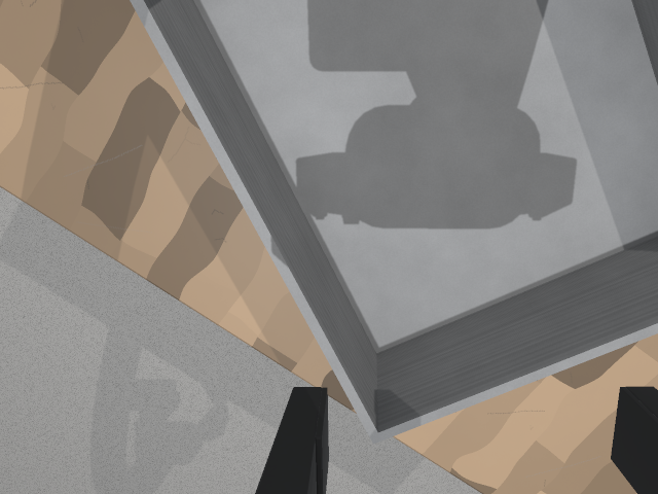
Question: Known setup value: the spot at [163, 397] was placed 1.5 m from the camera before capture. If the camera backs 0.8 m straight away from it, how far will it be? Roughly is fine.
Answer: It works out to 2.3 m.

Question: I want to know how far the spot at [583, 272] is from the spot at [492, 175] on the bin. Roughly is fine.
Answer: It comes to 0.08 m.

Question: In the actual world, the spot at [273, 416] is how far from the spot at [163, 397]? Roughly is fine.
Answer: I get 0.33 m.

